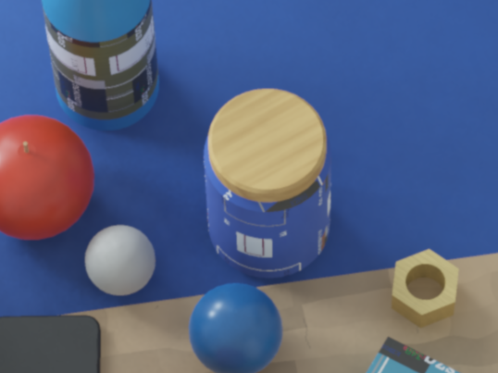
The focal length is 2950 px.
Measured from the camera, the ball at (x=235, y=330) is 1.74m away.
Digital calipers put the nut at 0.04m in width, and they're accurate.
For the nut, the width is 0.04m.
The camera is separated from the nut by 1.92m.
